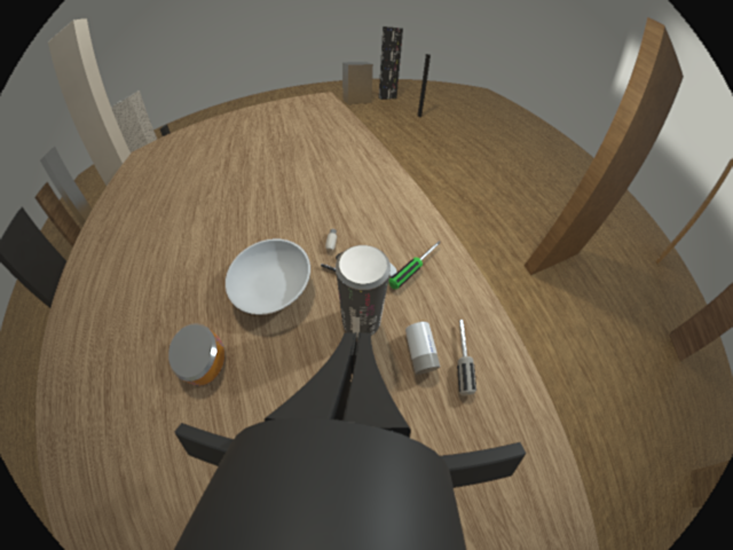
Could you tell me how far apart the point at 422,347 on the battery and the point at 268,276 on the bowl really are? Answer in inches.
10
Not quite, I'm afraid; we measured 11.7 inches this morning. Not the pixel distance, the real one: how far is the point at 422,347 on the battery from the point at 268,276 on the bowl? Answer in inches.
11.7
